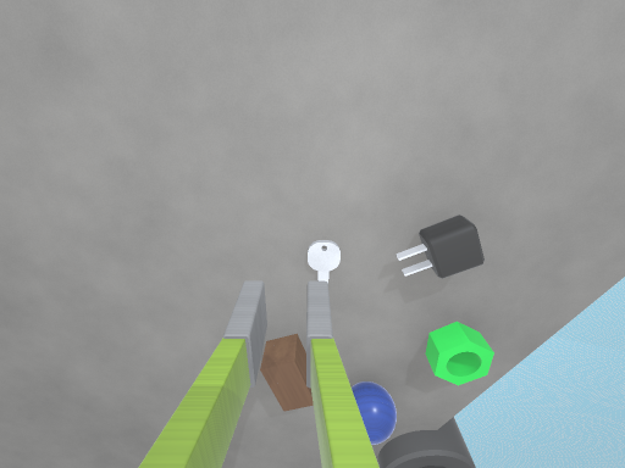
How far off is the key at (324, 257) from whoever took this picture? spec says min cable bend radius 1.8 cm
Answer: 19.1 cm
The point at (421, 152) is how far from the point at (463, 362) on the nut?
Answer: 16.5 cm
